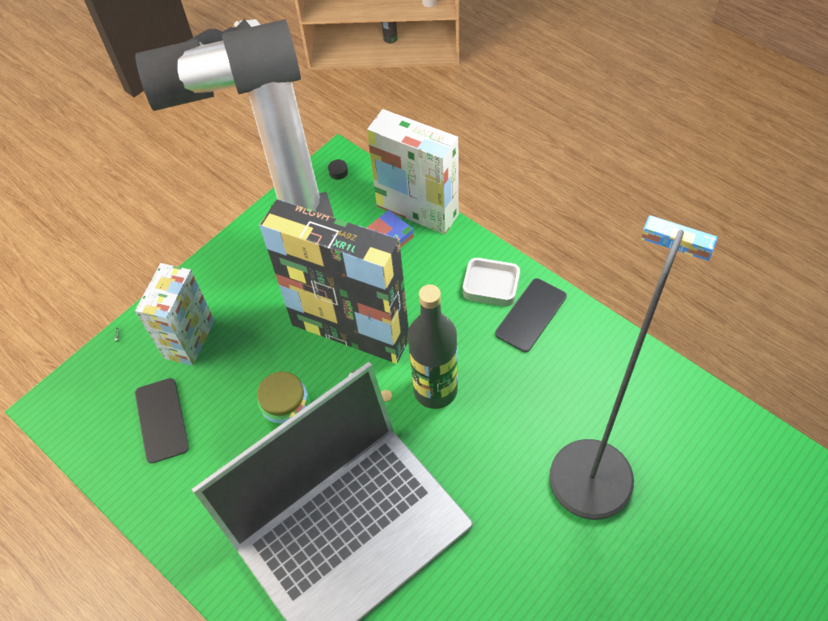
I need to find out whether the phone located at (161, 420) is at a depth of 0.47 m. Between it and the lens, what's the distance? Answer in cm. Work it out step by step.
Physical span: about 7.2 cm
Edges: (140, 424), (182, 416)
Span in pixels = sqrt((182 - 140)^2 + (424 - 416)^2) = 43 px
Focal length: about 860 px
Depth = focal length * physical span / span in pixels = 860 * 7.2 / 43 = 144.0 cm
